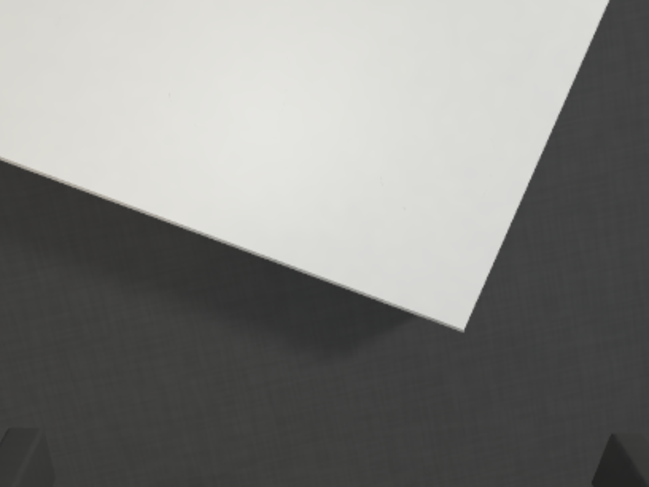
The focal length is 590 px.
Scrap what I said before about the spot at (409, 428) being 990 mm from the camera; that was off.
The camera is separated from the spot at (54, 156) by 132 mm.
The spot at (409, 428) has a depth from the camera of 179 mm.
